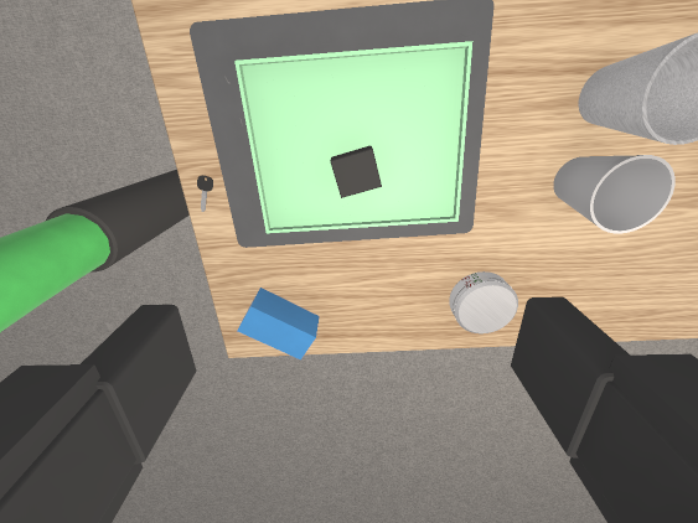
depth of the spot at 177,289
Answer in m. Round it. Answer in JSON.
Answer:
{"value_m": 1.5}
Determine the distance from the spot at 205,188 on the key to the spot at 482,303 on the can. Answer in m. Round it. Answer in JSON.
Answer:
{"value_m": 0.39}
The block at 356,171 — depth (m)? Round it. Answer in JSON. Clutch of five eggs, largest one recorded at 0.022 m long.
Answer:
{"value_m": 0.35}
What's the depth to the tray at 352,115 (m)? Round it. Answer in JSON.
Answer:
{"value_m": 0.36}
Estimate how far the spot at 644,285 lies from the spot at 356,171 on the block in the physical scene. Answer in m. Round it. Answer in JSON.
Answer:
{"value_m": 0.44}
